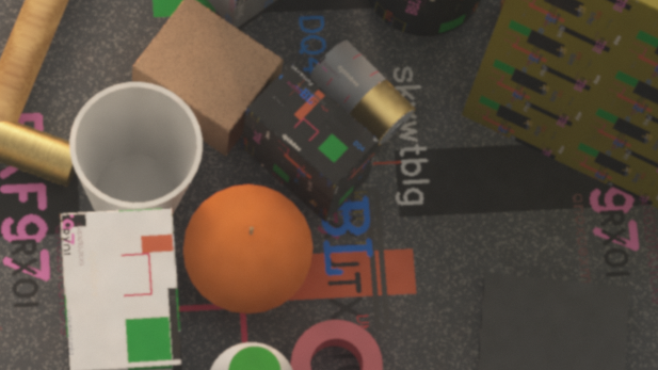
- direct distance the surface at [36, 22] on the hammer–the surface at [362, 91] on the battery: 0.2 m
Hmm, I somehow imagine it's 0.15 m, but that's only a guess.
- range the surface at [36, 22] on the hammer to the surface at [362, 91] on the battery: 0.2 m
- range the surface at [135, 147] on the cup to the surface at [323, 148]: 0.13 m
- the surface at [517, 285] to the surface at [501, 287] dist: 0.01 m
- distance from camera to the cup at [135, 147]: 1.72 m
